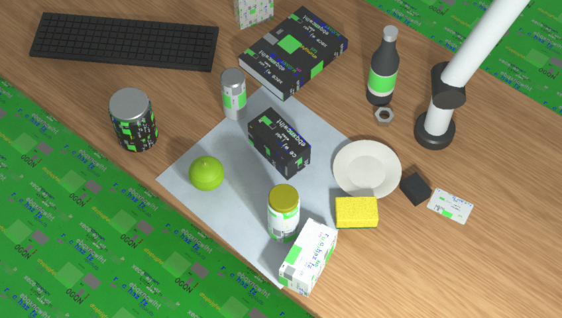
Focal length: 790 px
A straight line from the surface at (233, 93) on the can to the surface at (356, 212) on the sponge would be 0.36 metres long.
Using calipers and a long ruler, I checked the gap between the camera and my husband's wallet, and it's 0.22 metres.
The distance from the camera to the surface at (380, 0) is 2.95 metres.
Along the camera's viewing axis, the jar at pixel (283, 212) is 1.5 metres out.
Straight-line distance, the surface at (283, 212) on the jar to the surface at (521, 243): 0.51 metres.
